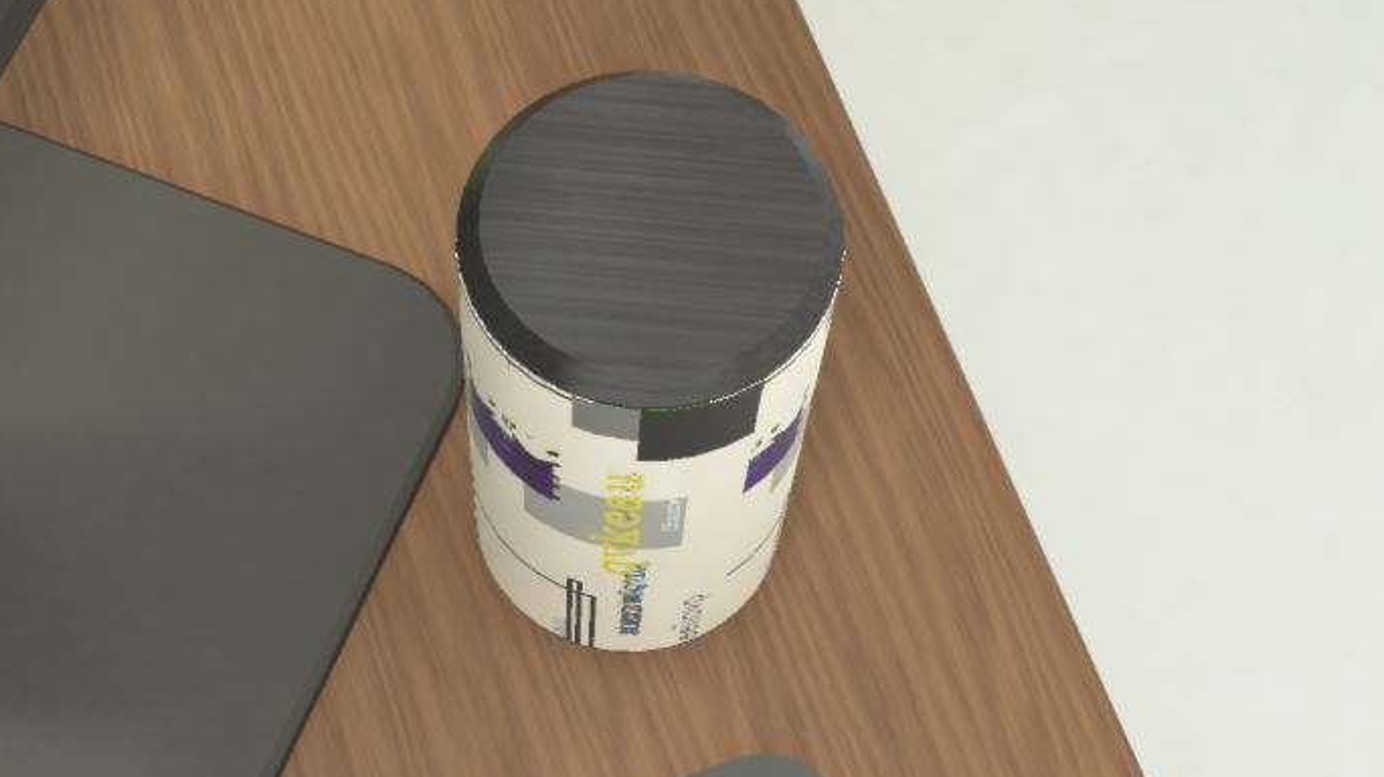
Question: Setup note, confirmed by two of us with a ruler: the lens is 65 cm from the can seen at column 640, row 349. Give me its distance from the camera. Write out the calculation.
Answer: Depth ≈ 65.0 cm (from the question)
No estimate is needed, so the answer is 65.0 cm.
